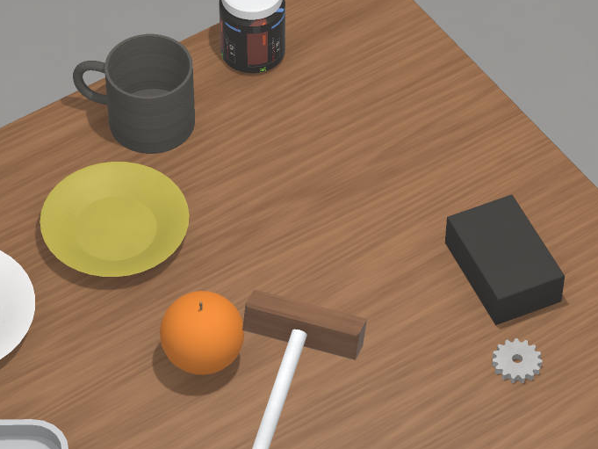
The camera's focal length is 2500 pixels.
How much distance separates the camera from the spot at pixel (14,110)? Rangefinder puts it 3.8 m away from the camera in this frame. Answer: Depth: 3.8 m.
